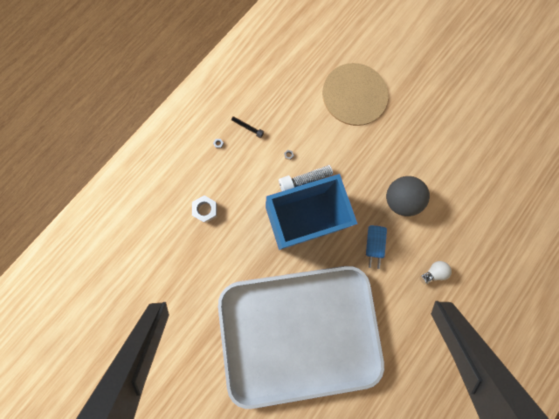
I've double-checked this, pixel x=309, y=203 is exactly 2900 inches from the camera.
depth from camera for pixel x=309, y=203 That 2900 inches doesn't fit this picture. I'd estimate 18.8 inches.
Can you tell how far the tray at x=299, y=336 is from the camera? Approximately 17.6 inches.
